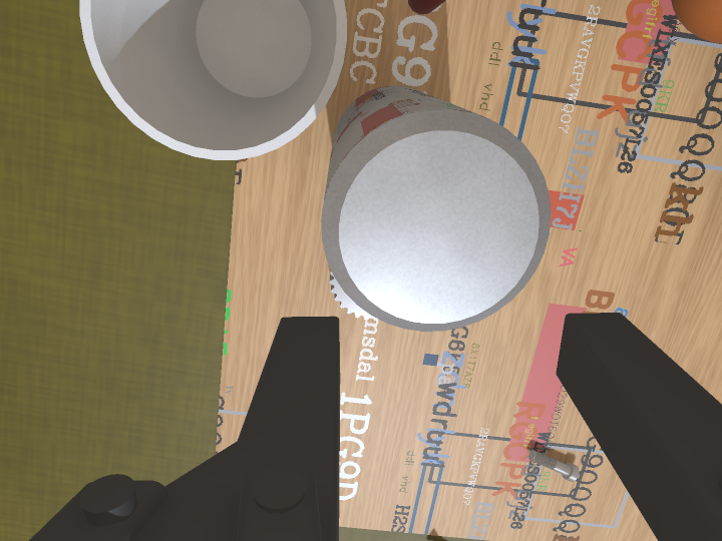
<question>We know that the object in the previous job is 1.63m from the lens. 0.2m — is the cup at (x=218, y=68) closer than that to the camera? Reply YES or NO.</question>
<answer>NO</answer>
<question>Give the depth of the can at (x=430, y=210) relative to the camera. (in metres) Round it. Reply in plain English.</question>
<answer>The camera is separated from the can at (x=430, y=210) by 0.13m.</answer>
